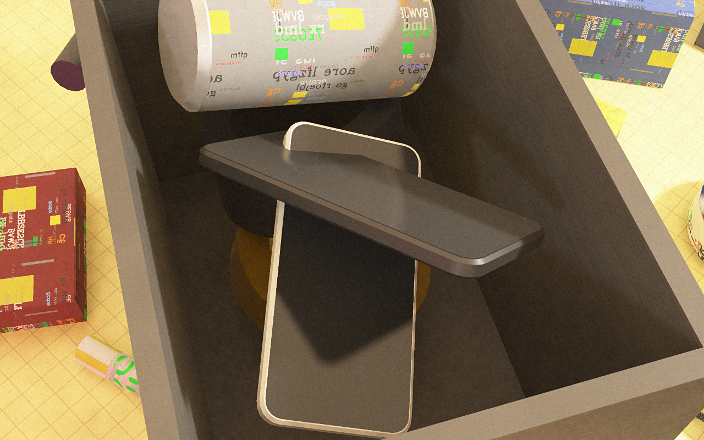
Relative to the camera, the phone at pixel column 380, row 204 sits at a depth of 36.7 cm.
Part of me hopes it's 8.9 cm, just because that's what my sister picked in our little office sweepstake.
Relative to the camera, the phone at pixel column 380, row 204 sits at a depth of 36.7 cm.
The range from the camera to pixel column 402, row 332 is 40.3 cm.
